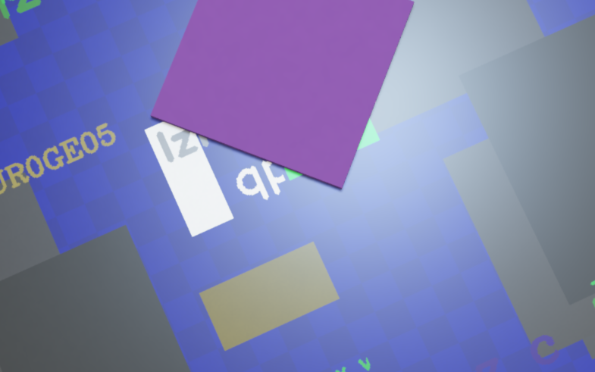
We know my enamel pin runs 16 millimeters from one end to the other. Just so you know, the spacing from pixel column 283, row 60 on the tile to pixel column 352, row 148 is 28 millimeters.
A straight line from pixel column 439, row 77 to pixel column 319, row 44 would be 31 millimeters long.
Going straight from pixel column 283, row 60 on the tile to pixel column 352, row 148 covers 28 millimeters.
